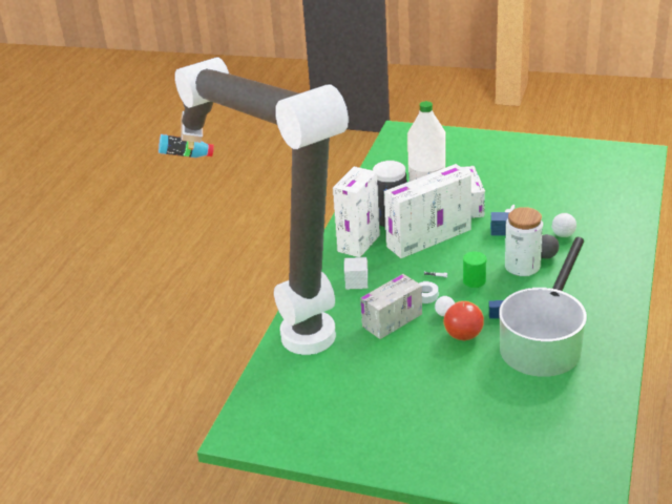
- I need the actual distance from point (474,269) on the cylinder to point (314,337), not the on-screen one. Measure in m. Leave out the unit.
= 0.4
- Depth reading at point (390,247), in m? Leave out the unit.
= 2.45
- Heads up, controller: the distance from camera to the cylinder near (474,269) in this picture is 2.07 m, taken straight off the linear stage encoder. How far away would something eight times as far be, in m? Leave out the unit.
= 16.56
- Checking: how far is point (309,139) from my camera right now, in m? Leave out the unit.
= 1.61
